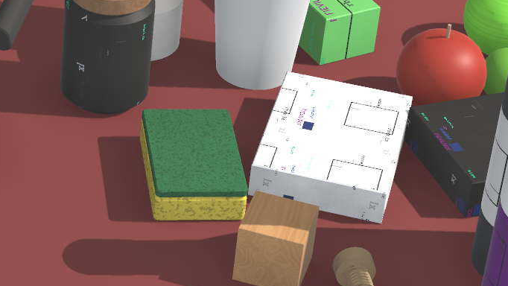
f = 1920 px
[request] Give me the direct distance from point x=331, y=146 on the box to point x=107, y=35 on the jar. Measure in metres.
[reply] Close to 0.17 meters.
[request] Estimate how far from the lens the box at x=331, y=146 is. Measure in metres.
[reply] Roughly 1.26 meters from the viewpoint.
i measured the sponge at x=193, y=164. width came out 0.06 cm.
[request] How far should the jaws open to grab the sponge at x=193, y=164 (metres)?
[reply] I think there's been a mix-up: it looks like 0.06 meters, not 0.06 cm.
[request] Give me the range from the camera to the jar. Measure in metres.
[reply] Around 1.28 meters.
